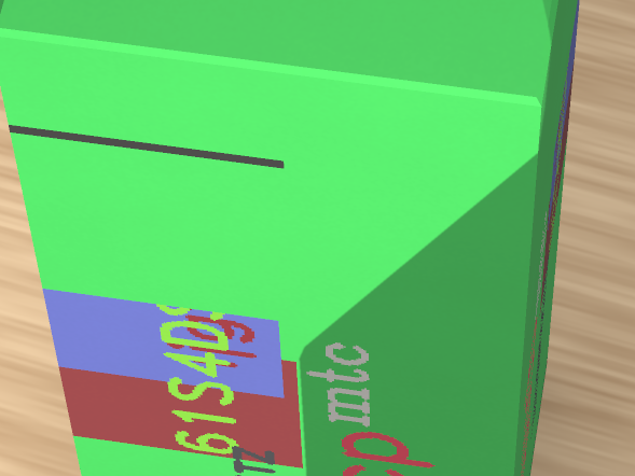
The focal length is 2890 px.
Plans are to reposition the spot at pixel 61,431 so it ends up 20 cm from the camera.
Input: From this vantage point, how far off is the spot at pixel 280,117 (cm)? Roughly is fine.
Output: Around 37 cm.
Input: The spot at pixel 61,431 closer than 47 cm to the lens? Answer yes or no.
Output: No.
